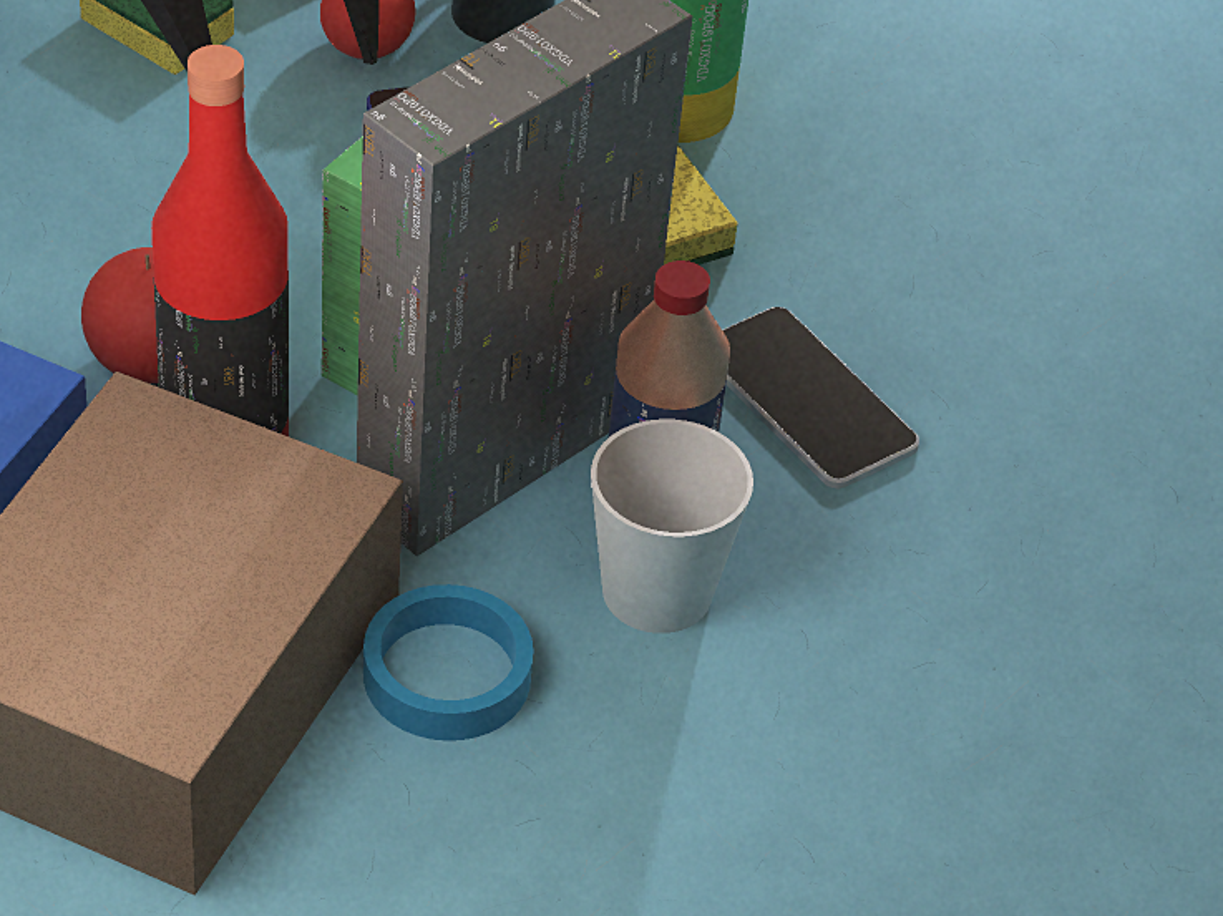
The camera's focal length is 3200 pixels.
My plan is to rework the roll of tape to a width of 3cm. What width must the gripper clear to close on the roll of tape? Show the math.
Distance from the camera ≈ 178.4 cm
Edge pixels: (364, 662), (531, 662)
Apparent size = 531 − 364 = 167 px
Actual size = distance from the camera × apparent size / focal length = 178.4 × 167 / 3200 = 9.3 cm
